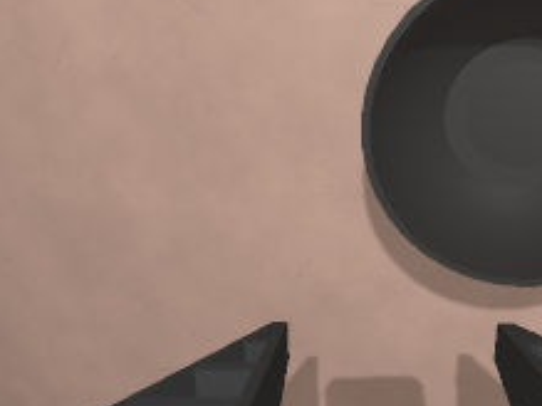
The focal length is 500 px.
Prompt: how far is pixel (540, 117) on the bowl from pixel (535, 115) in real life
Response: 0.2 centimeters.

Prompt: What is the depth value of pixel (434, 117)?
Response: 19.1 centimeters.

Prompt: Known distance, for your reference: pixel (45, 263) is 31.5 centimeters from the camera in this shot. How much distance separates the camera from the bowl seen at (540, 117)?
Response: 17.8 centimeters.

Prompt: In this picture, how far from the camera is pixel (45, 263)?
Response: 31.5 centimeters.

